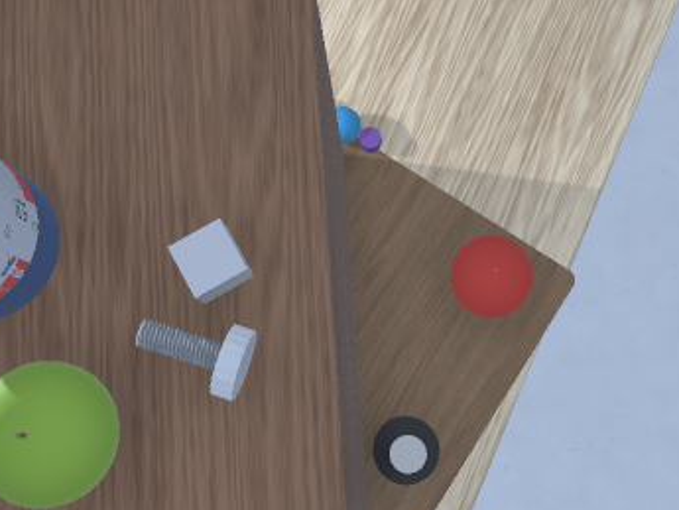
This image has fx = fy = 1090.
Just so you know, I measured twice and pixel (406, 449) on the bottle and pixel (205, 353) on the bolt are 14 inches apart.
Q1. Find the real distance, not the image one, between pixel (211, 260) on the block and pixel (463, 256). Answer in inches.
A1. 21.2 inches

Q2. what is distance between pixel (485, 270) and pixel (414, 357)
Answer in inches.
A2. 5.1 inches

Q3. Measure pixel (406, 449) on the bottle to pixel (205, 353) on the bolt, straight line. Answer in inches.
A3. 14 inches

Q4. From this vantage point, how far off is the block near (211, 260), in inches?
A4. 22.7 inches

